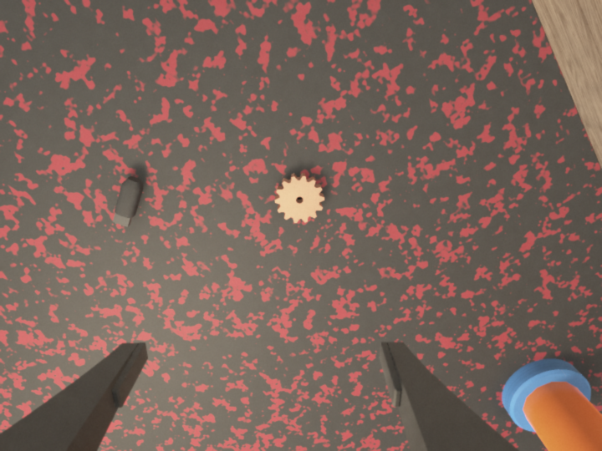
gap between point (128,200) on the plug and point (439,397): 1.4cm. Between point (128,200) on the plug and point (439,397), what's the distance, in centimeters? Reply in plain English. I think there's been a mix-up: it looks like 31cm, not 1.4cm.
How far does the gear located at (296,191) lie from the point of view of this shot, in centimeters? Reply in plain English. 35cm.
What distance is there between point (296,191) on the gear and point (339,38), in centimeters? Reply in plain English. It's about 13cm.
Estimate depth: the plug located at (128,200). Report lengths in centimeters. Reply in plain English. The depth is 34cm.
